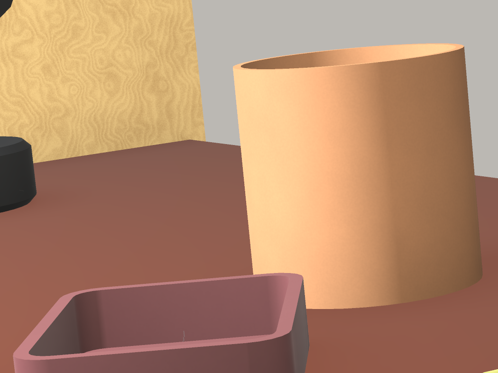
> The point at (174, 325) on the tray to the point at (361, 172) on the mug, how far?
Just about 3.6 inches.
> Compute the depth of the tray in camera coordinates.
That's 25.3 inches.
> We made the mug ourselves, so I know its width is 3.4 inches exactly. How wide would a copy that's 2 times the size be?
That would be 6.8 inches.
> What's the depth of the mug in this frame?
It's 26.7 inches away.
